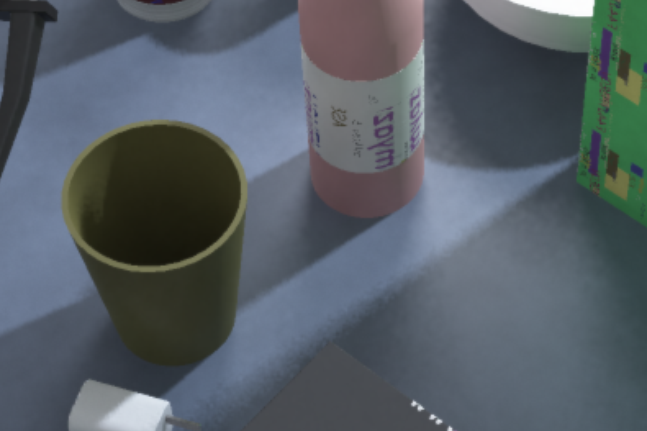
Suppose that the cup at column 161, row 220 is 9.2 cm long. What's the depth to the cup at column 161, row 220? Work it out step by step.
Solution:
True size = 9.2 cm, as given
Opposite edges: (120, 126), (224, 342)
Size in the image = √((224 - 120)² + (342 - 126)²) = 240 px
Focal length ≈ 2230 px
Depth = focal length × true size / size in the image = 2230 × 9.2 / 240 = 85.5 cm
